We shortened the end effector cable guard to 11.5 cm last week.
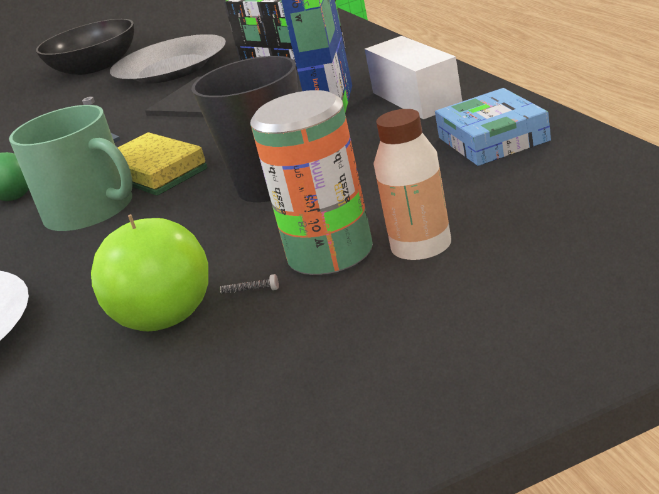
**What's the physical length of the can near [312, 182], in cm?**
13.2 cm

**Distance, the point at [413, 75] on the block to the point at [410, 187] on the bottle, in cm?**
26.5 cm

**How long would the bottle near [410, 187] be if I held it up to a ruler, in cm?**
10.8 cm

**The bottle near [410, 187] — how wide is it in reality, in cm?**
4.4 cm

